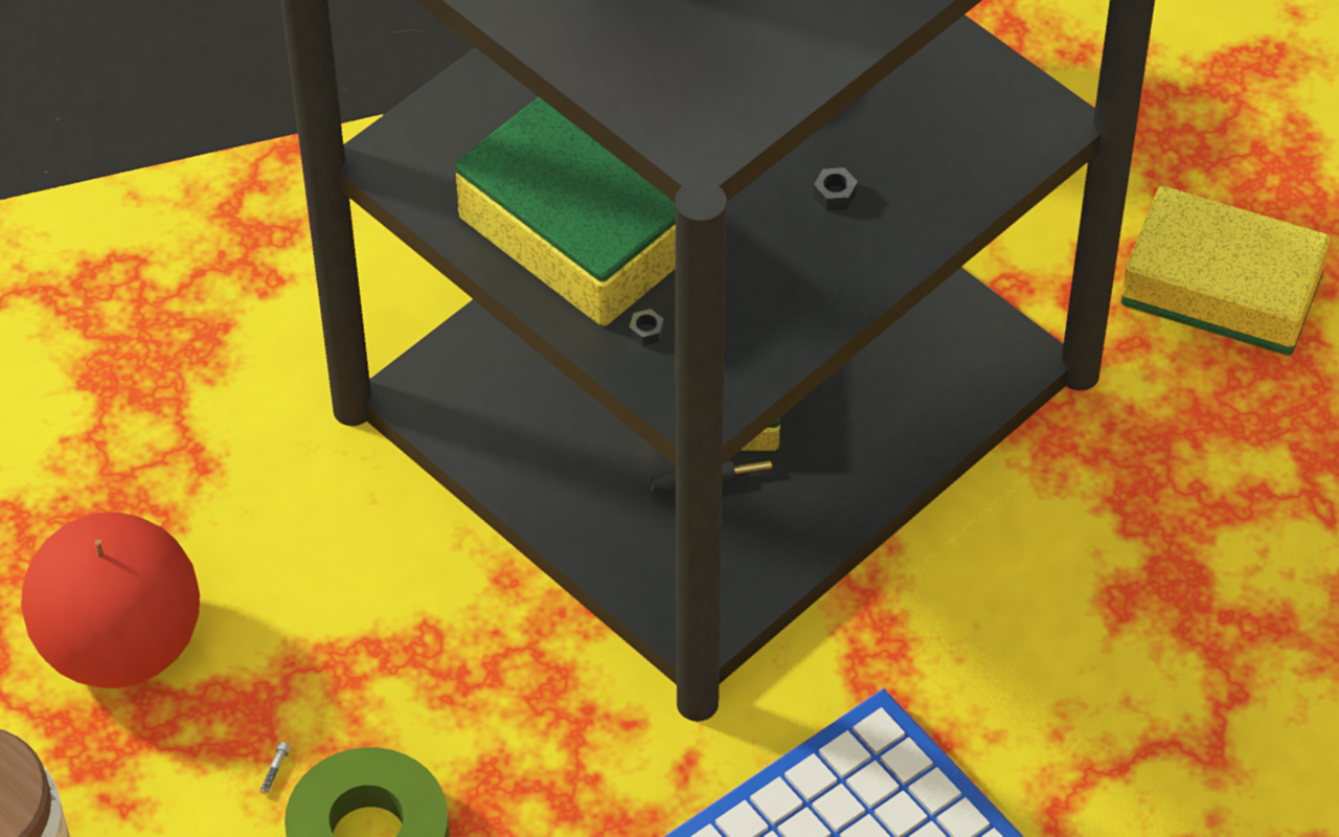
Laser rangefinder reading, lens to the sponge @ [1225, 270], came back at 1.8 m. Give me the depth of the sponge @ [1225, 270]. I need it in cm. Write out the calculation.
Depth ~ 180.0 cm (as stated)
So the depth is 180.0 cm.
